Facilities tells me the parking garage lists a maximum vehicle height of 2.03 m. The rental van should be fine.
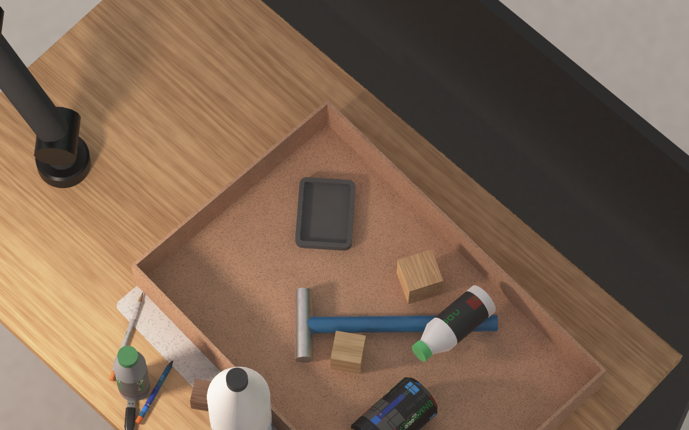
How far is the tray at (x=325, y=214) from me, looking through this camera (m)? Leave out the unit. 3.82
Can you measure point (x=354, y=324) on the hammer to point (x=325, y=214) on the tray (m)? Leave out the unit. 0.2
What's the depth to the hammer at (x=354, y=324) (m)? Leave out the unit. 3.72
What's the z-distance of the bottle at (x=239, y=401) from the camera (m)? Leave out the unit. 3.42
